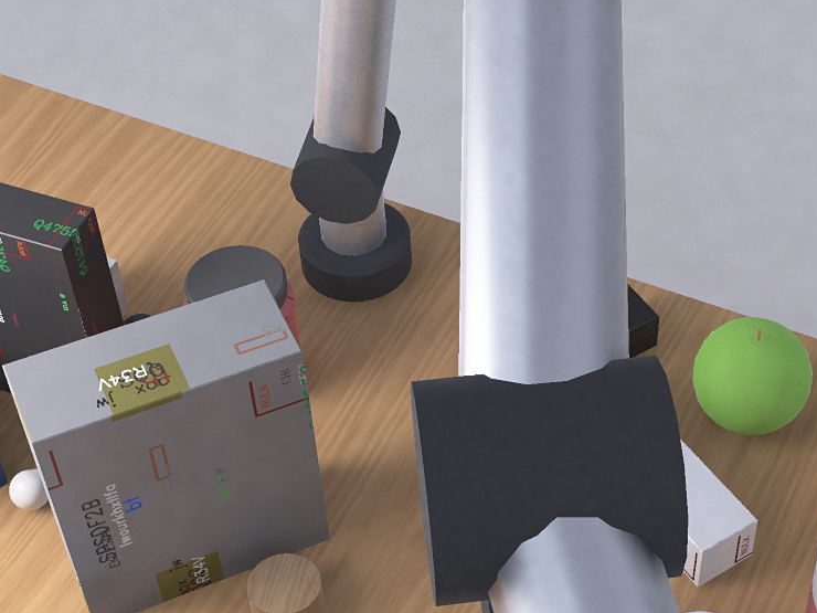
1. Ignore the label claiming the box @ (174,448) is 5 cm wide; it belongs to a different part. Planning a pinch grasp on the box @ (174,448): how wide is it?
16 cm
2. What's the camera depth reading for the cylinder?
It's about 111 cm away.
